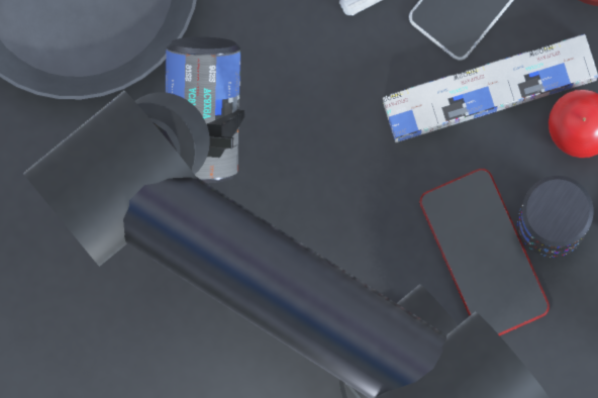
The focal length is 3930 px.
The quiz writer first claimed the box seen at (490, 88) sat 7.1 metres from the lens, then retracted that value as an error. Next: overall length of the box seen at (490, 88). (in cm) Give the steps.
Depth ≈ 372.5 cm
Endpoints: (389, 119), (591, 57)
Size in the image = √((591 − 389)² + (119 − 57)²) = 211 px
Actual size = depth × size in the image ÷ focal length = 372.5 × 211 ÷ 3930 = 20.0 cm
